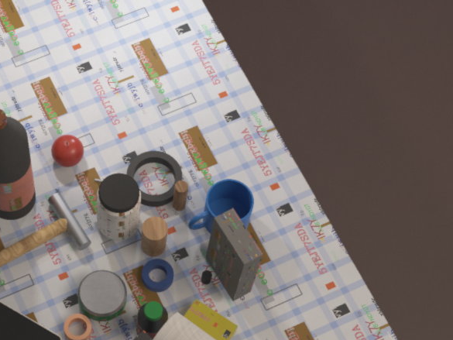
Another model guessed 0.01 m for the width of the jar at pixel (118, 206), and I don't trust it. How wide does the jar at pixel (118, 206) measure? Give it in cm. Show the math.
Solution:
Depth ≈ 195.8 cm
Opposite edges: (97, 206), (139, 206)
Apparent size = 139 - 97 = 42 px
Focal length ≈ 1150 px
Physical size = depth * apparent size / focal length = 195.8 * 42 / 1150 = 7.2 cm
